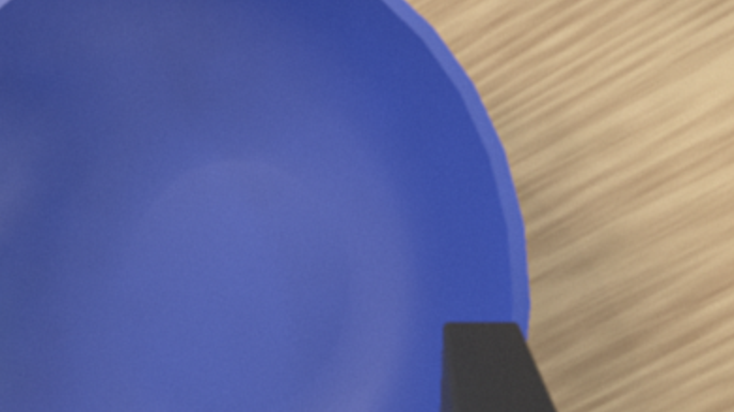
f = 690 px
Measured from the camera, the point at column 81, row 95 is 18.3 cm away.
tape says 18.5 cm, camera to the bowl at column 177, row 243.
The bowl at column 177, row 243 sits 18.5 cm from the camera.
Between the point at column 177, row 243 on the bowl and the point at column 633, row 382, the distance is 11.7 cm.
